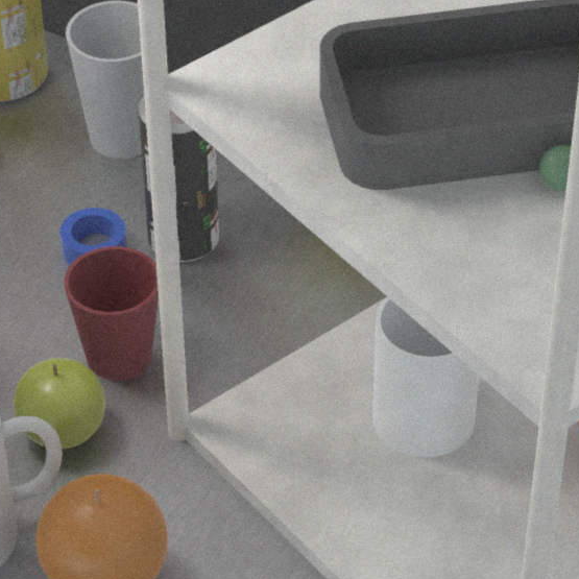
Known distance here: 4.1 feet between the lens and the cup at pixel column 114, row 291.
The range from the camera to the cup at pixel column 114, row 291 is 4.1 feet.
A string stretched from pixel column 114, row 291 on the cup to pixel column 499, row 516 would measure 0.8 feet.
